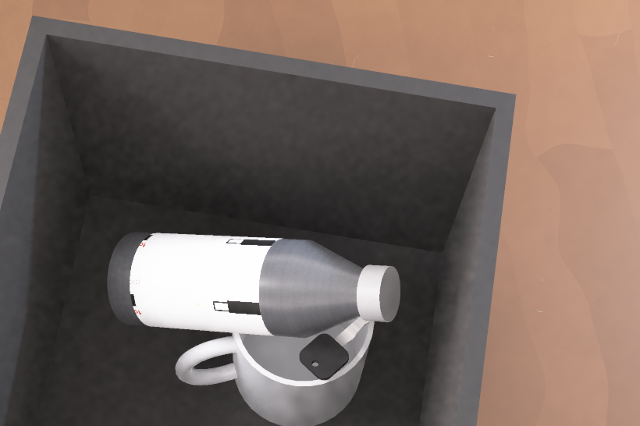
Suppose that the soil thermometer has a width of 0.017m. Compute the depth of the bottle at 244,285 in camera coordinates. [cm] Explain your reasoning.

Actual size ≈ 5.3 cm
Endpoints: (251, 333), (256, 237)
Size in pixels = √((256 − 251)² + (333 − 237)²) = 96 px
Focal length ≈ 1390 px
Depth = focal length × actual size ÷ size in pixels = 1390 × 5.3 ÷ 96 = 76.7 cm
